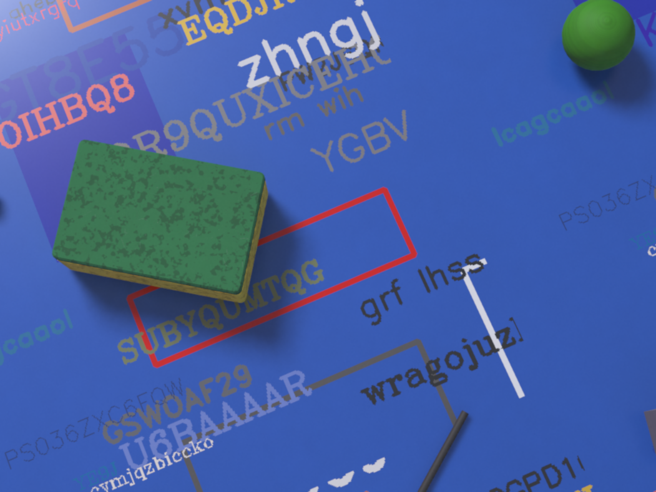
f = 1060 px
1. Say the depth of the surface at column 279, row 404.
58.3 centimetres
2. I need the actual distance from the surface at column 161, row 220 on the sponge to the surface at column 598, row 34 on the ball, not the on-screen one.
25.7 centimetres
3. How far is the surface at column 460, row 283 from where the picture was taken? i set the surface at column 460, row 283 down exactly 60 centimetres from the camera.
60 centimetres
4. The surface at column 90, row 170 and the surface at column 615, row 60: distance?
29.7 centimetres
